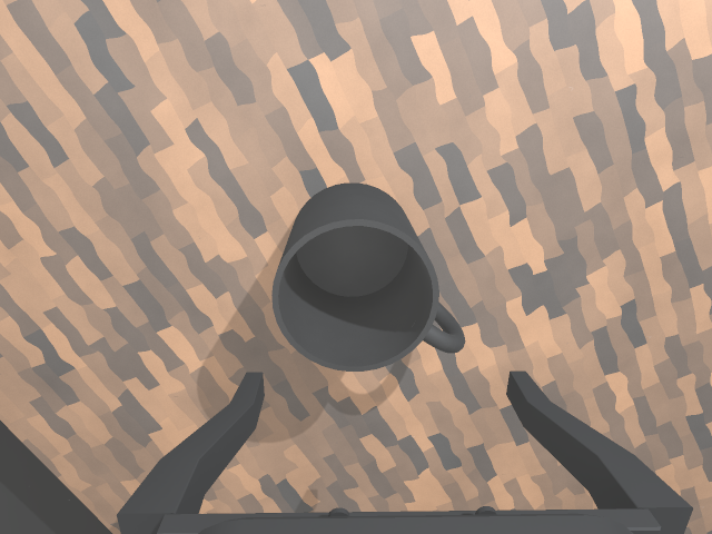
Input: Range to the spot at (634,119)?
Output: The spot at (634,119) sits 27.2 centimeters from the camera.
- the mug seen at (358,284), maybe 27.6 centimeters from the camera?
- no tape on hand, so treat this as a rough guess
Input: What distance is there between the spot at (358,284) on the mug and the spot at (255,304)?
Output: Measured point to point, the spot at (358,284) on the mug and the spot at (255,304) are 7.1 centimeters apart.
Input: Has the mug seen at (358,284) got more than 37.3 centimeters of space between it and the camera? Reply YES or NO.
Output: NO
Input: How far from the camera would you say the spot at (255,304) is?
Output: The z-distance from the camera to the spot at (255,304) is 30.7 centimeters.
